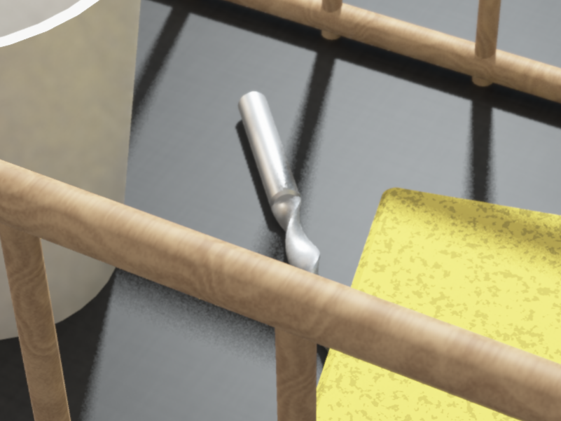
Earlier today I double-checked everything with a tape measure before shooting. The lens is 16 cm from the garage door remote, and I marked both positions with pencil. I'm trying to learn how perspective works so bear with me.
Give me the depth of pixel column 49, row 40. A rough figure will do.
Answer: Depth: 32 cm.
